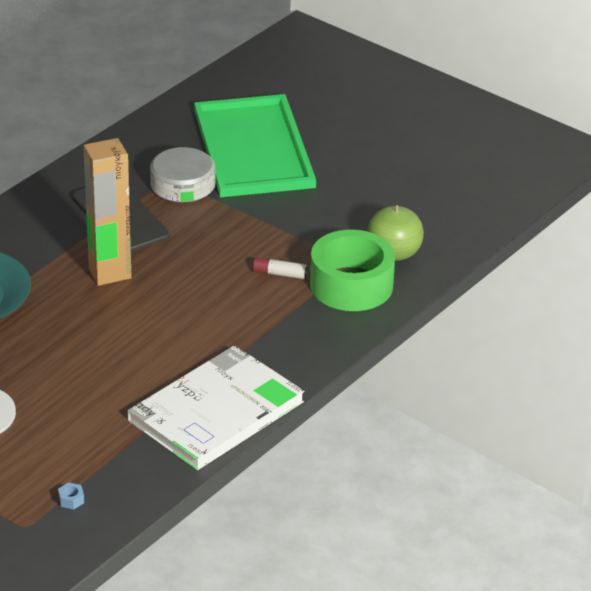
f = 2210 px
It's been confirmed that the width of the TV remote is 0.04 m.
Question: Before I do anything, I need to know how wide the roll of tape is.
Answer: 0.1 m

